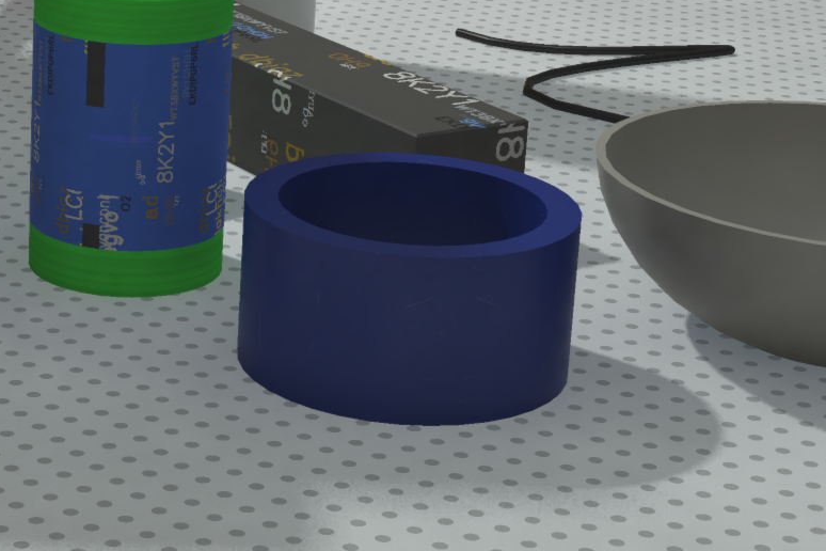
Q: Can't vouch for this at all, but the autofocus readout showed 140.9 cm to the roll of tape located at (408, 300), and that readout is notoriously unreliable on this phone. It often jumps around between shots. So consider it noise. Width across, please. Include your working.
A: Depth ≈ 67.4 cm
Edge pixels: (240, 278), (573, 299)
Apparent size = sqrt((573 - 240)^2 + (299 - 278)^2) = 334 px
Focal length ≈ 2430 px
Physical size = depth * apparent size / focal length = 67.4 * 334 / 2430 = 9.3 cm
